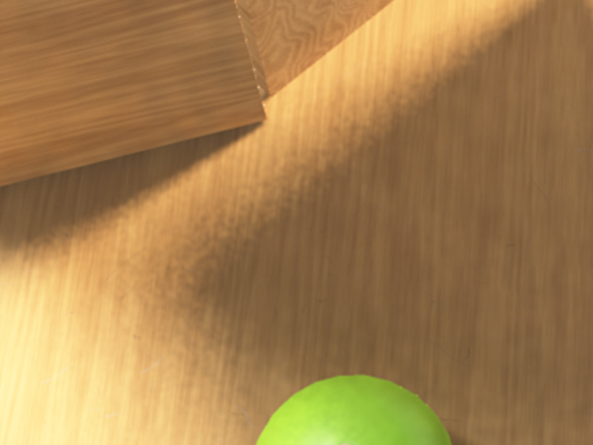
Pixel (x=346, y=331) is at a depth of 0.656 meters.
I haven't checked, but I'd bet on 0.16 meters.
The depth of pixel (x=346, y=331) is 0.656 meters.
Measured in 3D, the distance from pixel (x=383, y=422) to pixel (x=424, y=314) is 0.087 meters.
